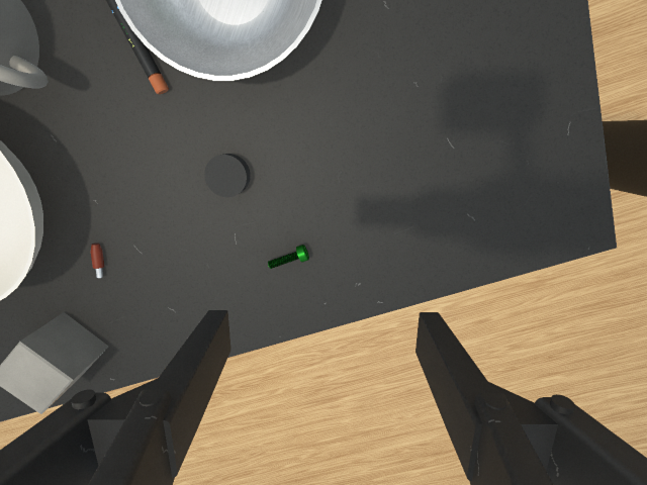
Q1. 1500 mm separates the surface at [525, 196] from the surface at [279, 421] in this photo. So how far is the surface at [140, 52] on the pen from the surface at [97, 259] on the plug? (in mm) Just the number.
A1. 220

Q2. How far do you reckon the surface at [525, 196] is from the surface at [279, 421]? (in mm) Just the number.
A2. 1500

